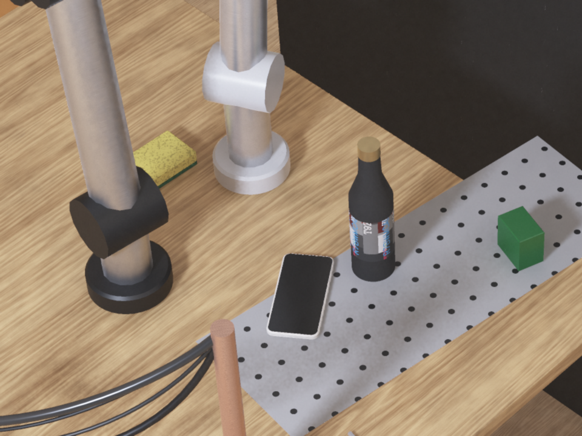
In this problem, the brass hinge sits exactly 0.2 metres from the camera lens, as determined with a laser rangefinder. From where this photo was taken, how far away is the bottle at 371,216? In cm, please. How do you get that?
Physical size ≈ 5.9 cm
Edges: (348, 210), (393, 208)
Size in pixels = √((393 - 348)² + (210 - 208)²) = 45 px
Focal length ≈ 2170 px
Distance = focal length · physical size / size in pixels = 2170 · 5.9 / 45 = 284.5 cm
